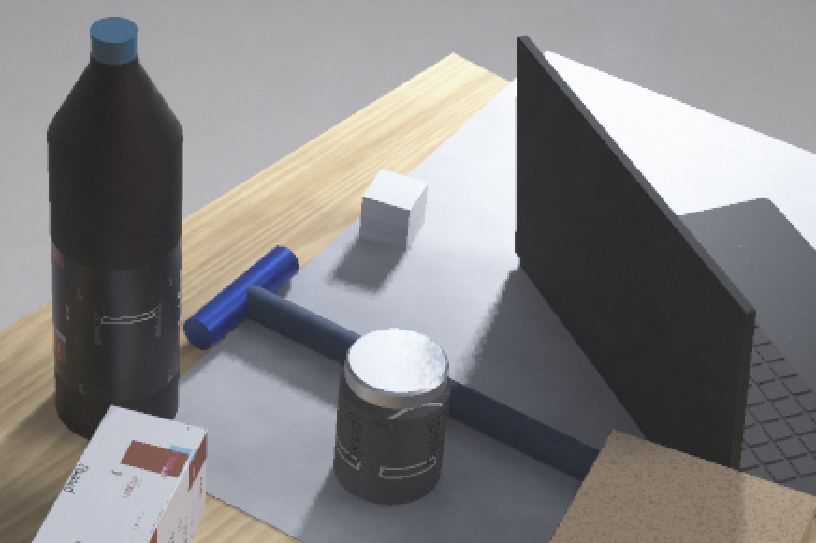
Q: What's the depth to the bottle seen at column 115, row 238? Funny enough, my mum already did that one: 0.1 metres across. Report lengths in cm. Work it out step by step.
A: Real span = 10.0 cm (as stated)
Opposite edges: (51, 228), (180, 228)
Span in pixels = 180 - 51 = 129 px
Focal length ~ 2330 px
Distance from the camera = focal length * real span / span in pixels = 2330 * 10.0 / 129 = 180.6 cm
